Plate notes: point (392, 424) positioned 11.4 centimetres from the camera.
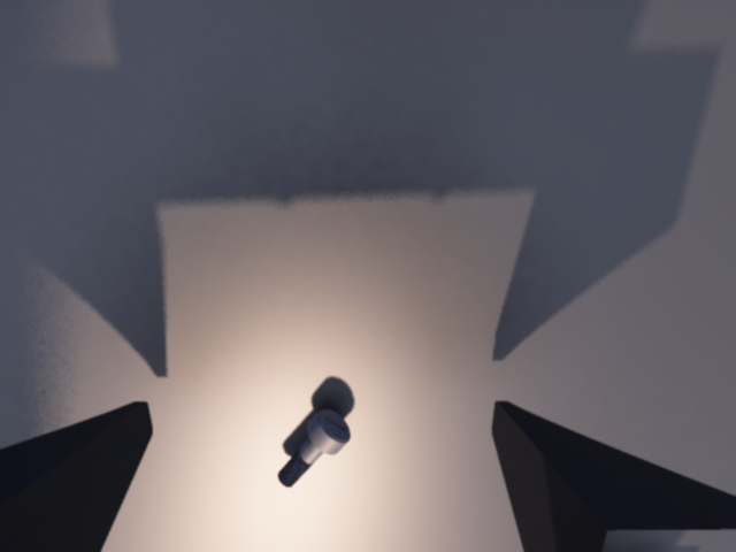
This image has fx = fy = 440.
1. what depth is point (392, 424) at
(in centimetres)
It's 11.4 centimetres away.
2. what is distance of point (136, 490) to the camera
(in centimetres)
Depth: 11.8 centimetres.
